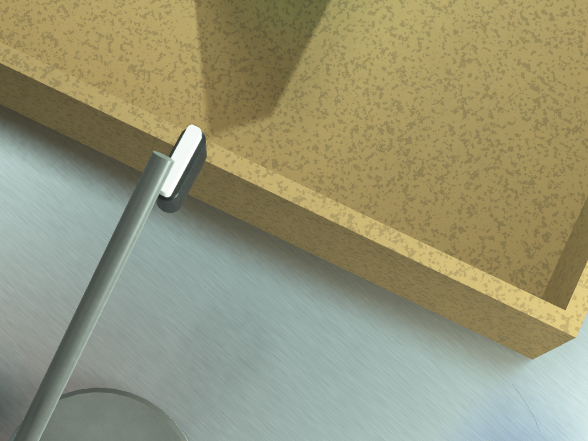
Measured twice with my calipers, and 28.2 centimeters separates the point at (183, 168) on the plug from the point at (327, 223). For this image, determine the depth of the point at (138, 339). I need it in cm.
102.1
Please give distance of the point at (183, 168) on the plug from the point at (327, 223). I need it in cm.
28.2
